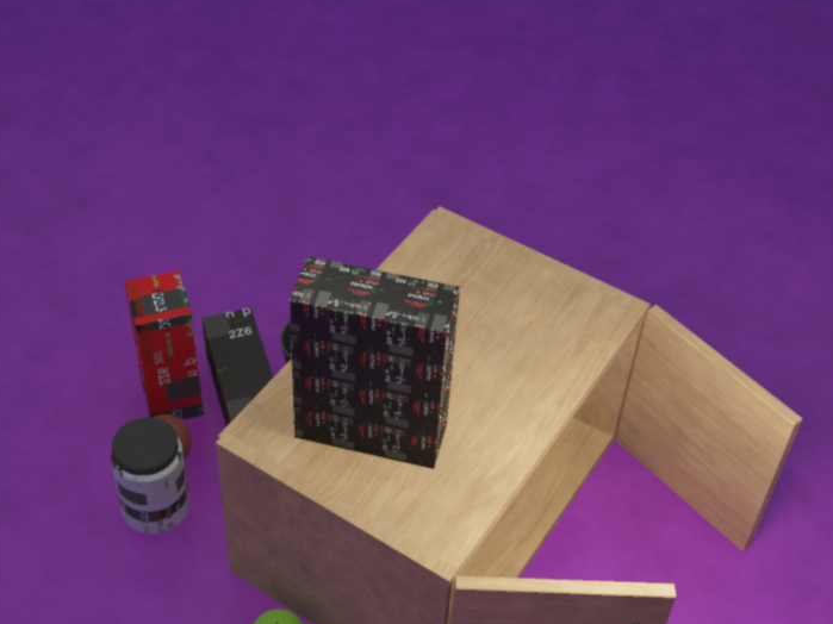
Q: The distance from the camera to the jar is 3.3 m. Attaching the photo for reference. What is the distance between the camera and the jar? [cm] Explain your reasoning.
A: Distance = 330.0 cm (given)
Answer: 330.0 cm
